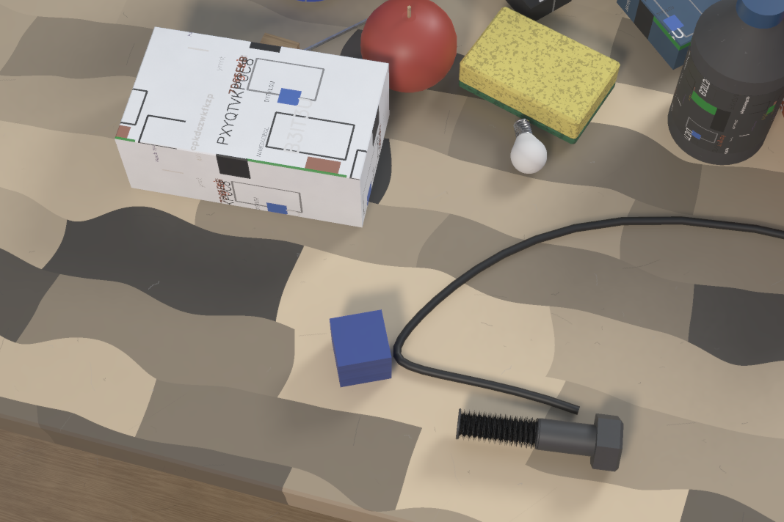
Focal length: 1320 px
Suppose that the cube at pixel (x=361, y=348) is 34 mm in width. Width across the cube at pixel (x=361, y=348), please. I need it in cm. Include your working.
Actual size ≈ 3.4 cm (your figure)
No estimate is needed, so the answer is 3.4 cm.
